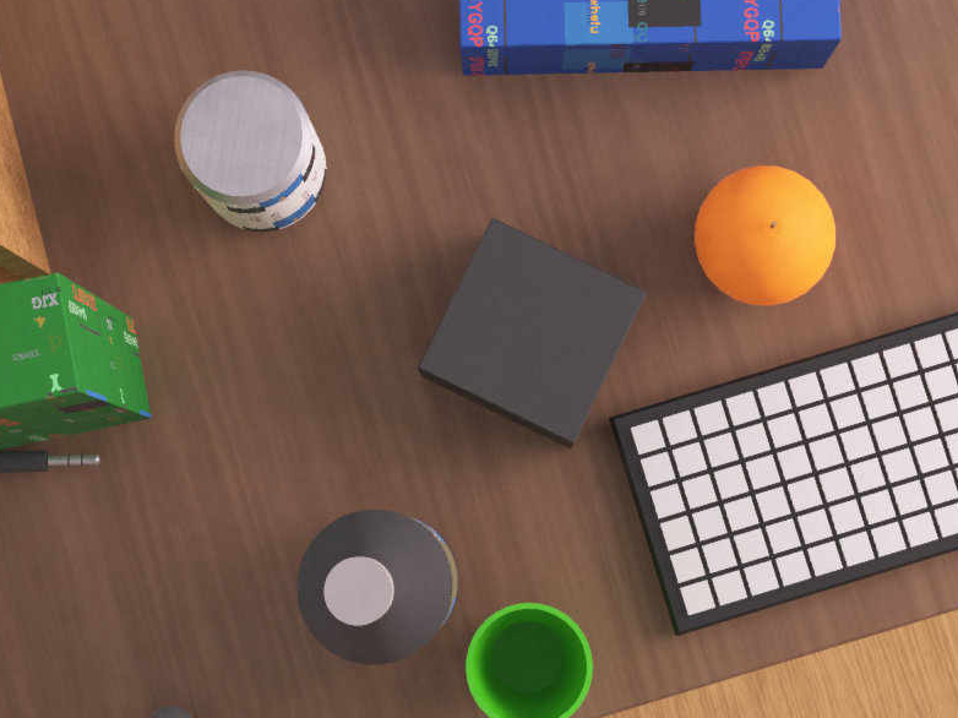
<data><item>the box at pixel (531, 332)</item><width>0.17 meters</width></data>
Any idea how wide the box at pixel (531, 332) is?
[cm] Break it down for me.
Physical span ≈ 17.0 cm (from the question)
Answer: 17.0 cm
